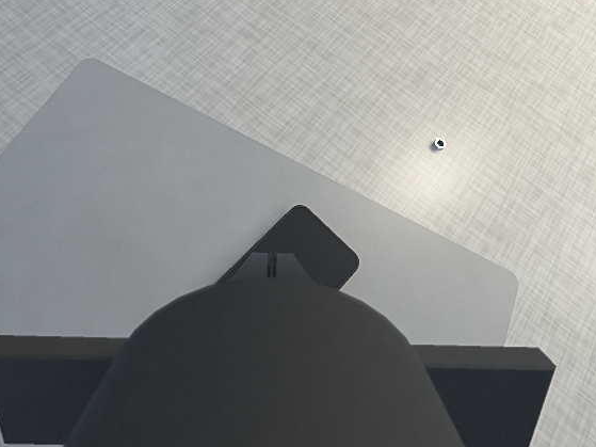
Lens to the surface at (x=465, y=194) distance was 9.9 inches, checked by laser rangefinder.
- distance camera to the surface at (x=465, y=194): 9.9 inches.
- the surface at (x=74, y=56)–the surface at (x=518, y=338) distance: 12.7 inches.
